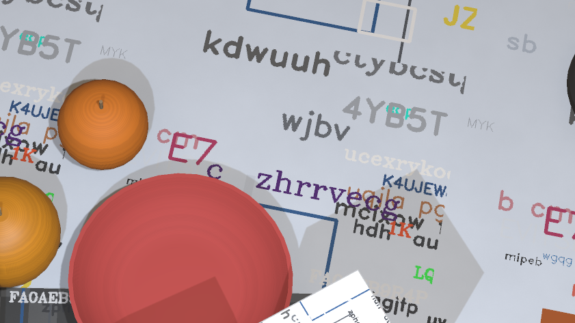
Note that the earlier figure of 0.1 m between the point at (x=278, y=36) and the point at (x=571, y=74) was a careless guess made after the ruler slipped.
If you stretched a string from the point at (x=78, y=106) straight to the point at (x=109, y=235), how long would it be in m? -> Approximately 0.1 m.
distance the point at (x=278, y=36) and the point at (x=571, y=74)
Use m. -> Approximately 0.2 m.
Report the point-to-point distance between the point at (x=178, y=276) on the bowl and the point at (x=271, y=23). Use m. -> Approximately 0.2 m.
